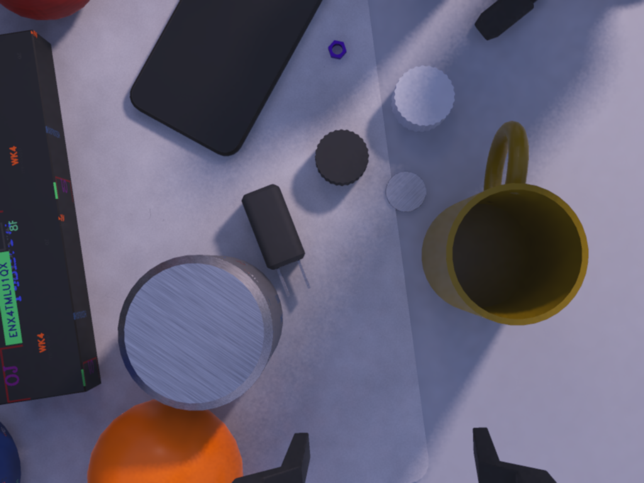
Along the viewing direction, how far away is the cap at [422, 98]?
533 millimeters

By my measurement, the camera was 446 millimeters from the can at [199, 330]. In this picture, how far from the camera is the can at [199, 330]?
446 millimeters

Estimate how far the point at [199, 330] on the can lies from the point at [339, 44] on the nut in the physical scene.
203 millimeters

